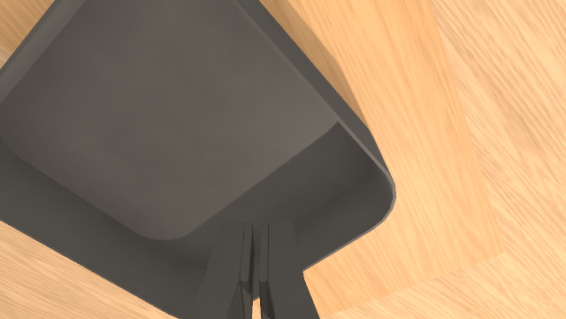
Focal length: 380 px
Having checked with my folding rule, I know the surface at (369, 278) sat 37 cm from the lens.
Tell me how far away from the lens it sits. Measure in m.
0.37
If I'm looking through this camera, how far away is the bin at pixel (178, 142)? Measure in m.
0.274
